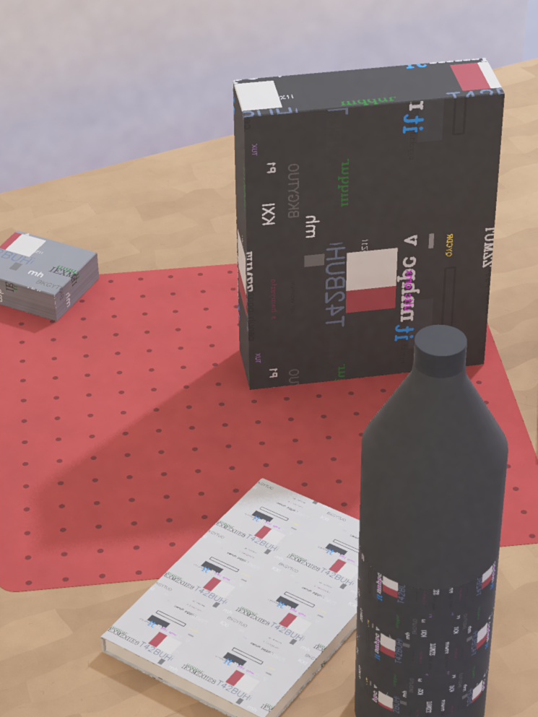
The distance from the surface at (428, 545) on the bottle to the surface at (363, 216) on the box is 41 centimeters.
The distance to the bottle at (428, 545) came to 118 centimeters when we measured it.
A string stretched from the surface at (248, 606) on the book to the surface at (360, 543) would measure 20 centimeters.
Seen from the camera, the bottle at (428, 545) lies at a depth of 118 centimeters.
